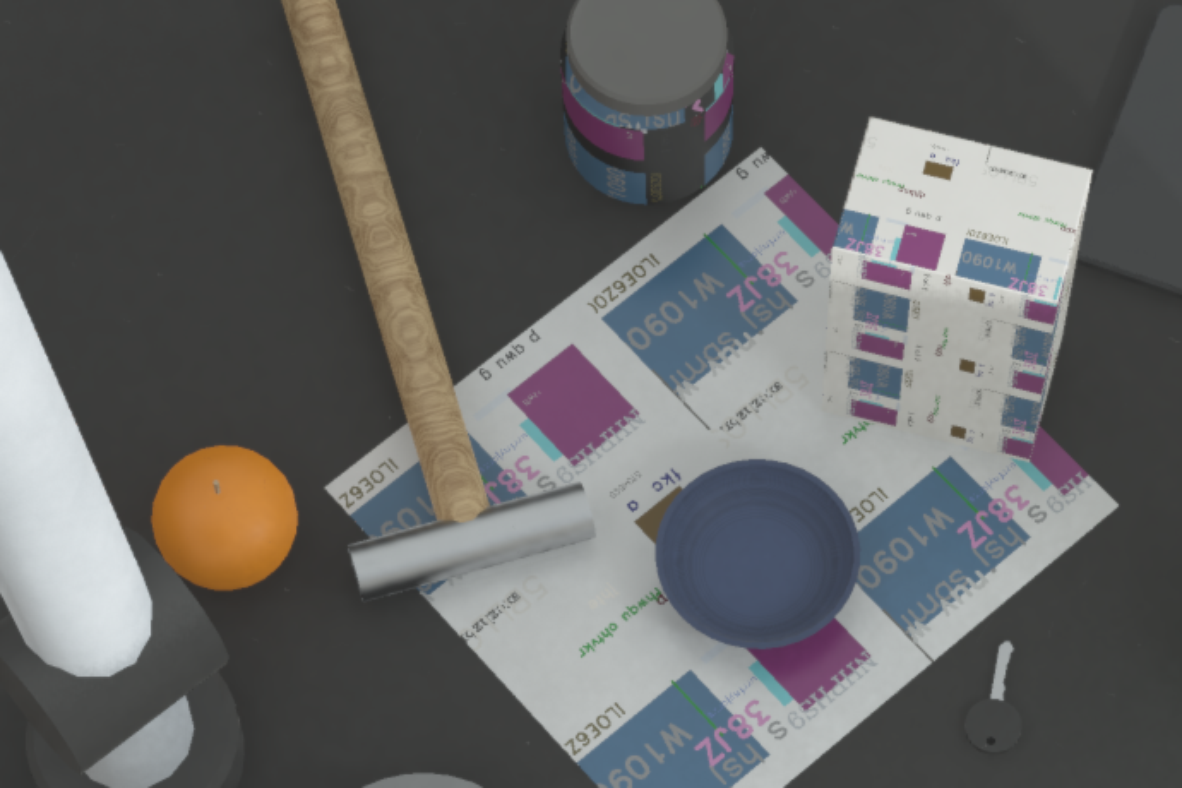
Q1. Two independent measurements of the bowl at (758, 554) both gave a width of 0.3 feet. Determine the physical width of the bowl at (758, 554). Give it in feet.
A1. 0.3 feet

